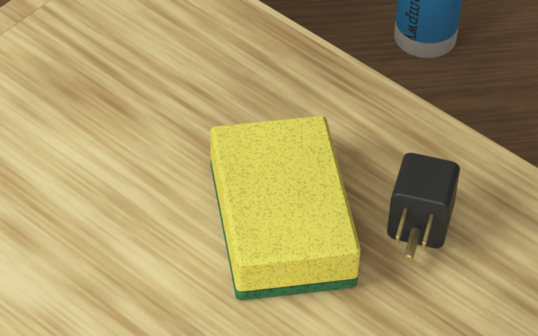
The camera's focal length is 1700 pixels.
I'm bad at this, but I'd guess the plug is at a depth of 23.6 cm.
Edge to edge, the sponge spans 6.2 cm.
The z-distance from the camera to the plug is 80 cm.
